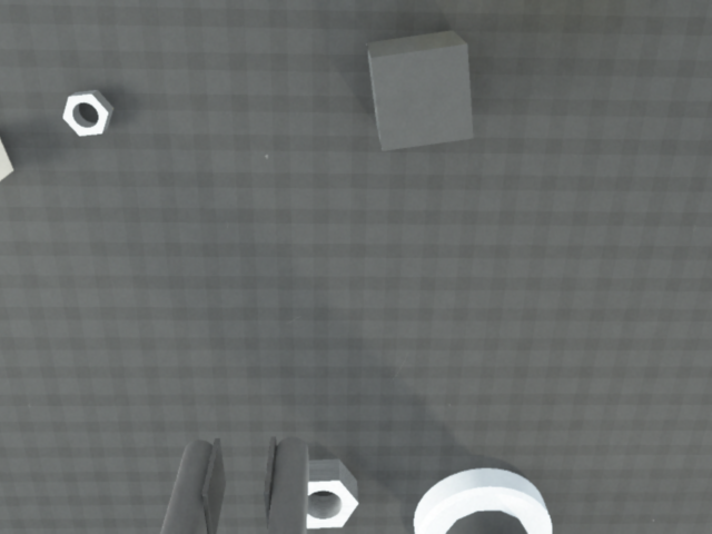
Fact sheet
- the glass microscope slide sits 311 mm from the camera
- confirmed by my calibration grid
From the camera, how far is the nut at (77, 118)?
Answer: That's 352 mm.
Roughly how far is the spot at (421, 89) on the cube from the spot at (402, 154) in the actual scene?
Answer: Looks like 60 mm.
